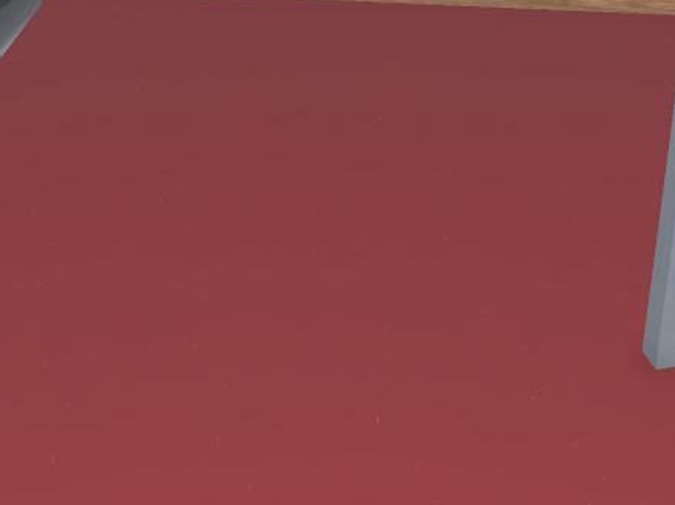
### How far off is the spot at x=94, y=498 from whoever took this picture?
5.8 feet.

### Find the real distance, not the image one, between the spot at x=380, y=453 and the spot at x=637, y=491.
1 foot.

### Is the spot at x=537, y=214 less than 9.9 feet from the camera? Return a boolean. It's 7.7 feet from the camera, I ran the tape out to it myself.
True

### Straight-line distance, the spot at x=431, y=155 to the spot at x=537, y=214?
0.8 feet.

